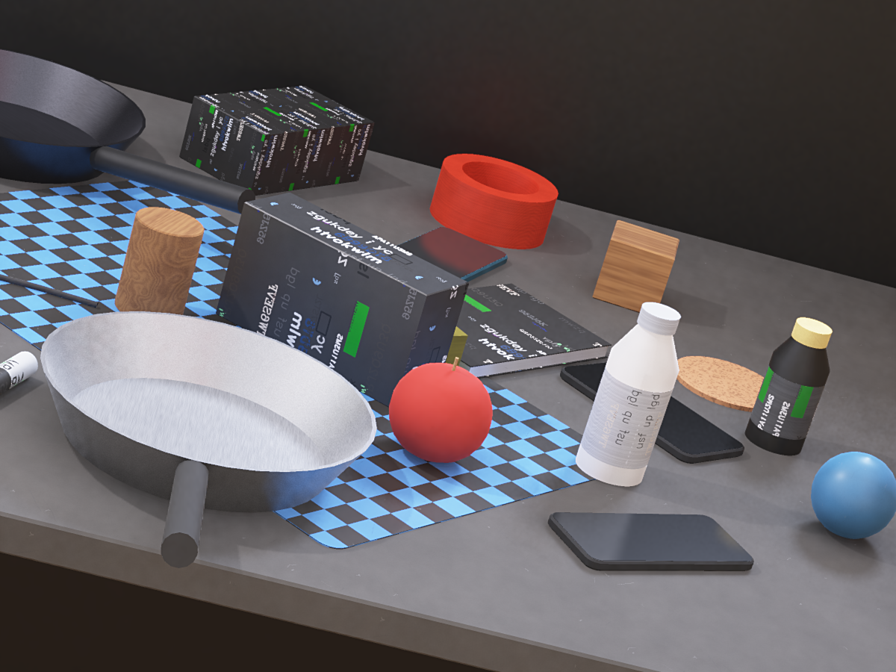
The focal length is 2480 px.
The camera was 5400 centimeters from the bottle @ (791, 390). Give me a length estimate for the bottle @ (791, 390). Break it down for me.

5400 centimeters can't be right, so I'll go by the picture.
Distance from the camera ~ 202.2 cm
Edges: (769, 451), (815, 320)
Apparent size = sqrt((815 - 769)**2 + (451 - 320)**2) = 139 px
Physical size = distance from the camera * apparent size / focal length = 202.2 * 139 / 2480 = 11.3 cm
